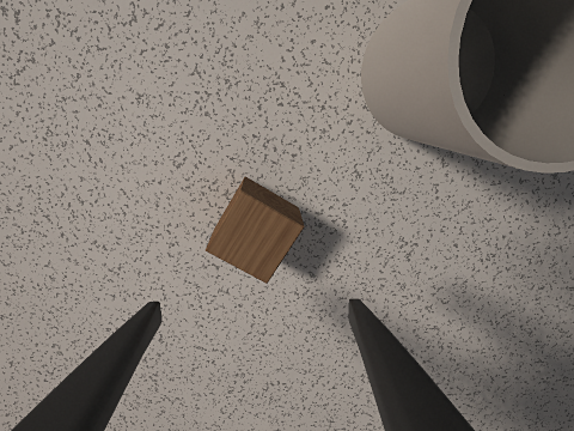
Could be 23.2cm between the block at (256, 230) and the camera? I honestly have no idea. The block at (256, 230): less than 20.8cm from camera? yes
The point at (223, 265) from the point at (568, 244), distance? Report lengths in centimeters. 21.3cm
